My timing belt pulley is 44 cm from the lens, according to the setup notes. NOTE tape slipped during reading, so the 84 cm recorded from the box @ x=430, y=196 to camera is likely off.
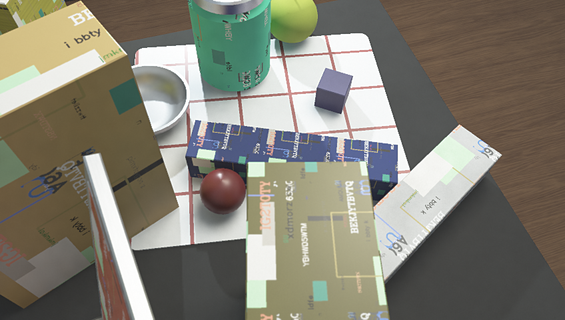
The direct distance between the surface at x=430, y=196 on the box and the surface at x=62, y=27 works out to 32 cm.
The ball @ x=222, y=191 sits 42 cm from the camera.
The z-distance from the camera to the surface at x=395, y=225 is 41 cm.
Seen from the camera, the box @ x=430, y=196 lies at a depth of 42 cm.
